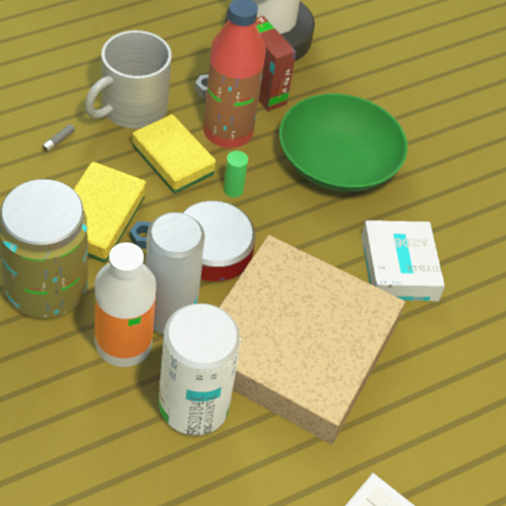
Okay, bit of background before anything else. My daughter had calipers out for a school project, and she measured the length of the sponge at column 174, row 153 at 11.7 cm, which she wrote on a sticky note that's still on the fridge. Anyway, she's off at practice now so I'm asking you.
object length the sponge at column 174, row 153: 11.7 cm
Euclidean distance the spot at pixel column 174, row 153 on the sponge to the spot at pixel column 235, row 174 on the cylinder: 10.3 cm
